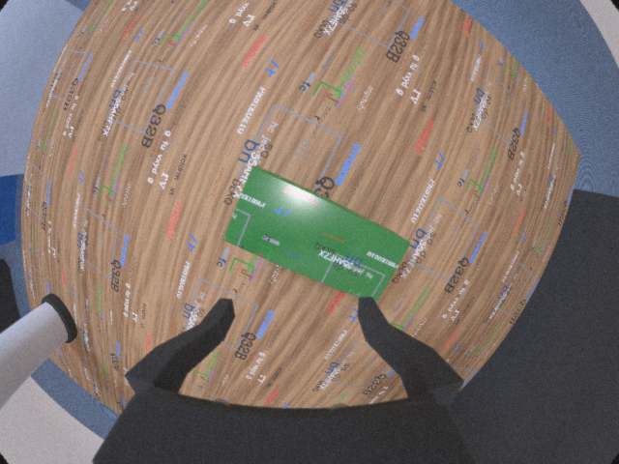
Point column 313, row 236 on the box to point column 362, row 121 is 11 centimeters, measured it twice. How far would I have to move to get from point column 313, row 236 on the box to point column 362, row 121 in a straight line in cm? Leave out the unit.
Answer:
11
